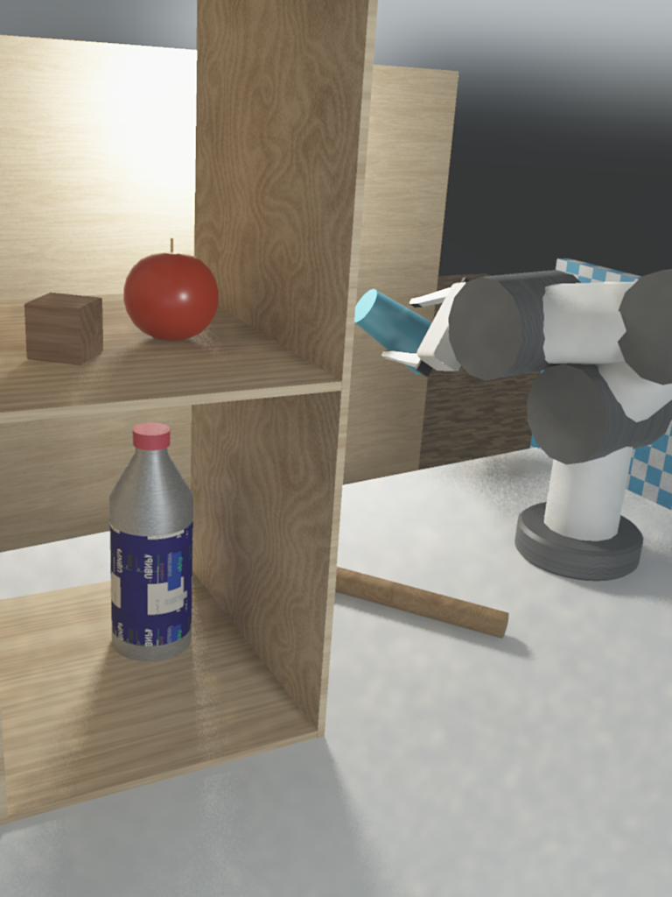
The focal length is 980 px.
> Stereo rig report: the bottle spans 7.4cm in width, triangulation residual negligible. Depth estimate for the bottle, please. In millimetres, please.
881 mm.
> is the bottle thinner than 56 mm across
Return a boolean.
False
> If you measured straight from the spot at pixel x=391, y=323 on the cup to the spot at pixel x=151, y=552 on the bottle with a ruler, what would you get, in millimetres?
611 mm.
